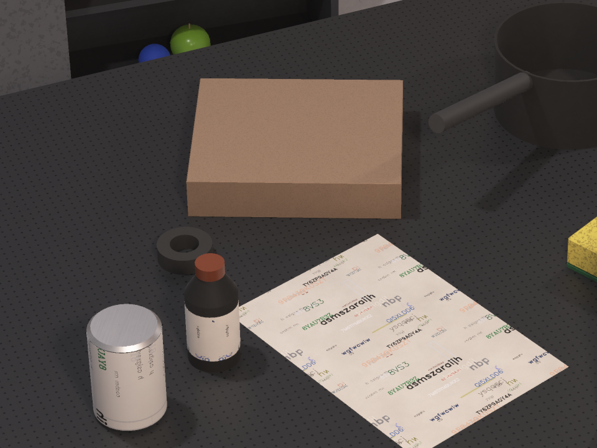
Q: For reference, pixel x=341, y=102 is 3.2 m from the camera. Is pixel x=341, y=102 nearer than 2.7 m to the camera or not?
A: No
